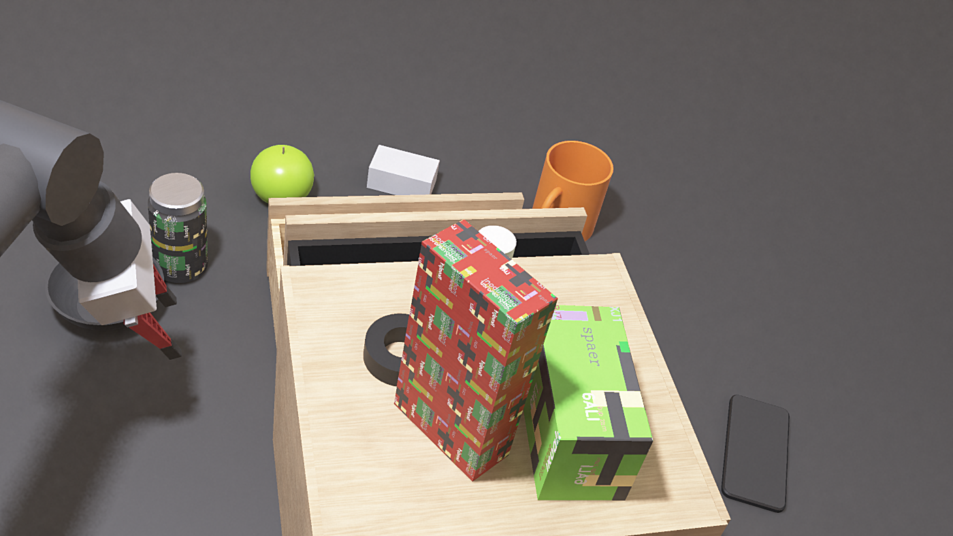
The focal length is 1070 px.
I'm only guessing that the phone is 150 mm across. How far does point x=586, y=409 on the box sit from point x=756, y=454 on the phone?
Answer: Approximately 487 mm.
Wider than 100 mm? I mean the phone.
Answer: No.
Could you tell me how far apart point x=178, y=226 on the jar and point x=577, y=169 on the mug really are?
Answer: Approximately 520 mm.
